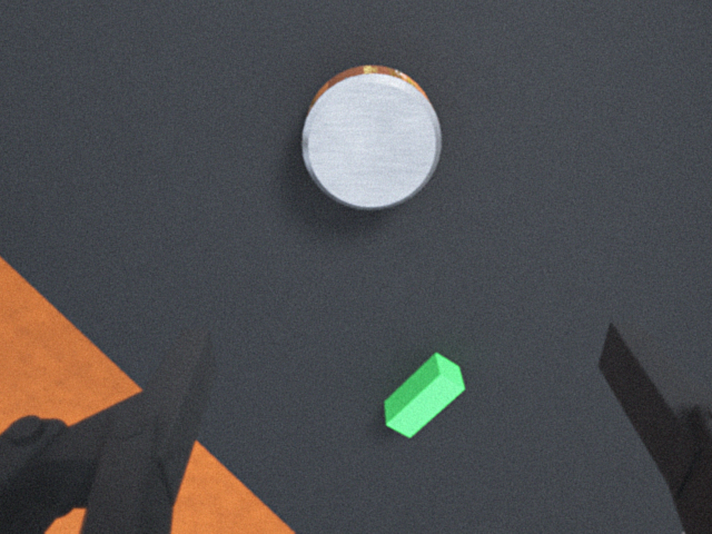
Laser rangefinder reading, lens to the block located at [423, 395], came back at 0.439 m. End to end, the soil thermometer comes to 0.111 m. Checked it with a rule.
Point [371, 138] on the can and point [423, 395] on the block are 0.221 m apart.
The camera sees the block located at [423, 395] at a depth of 0.439 m.
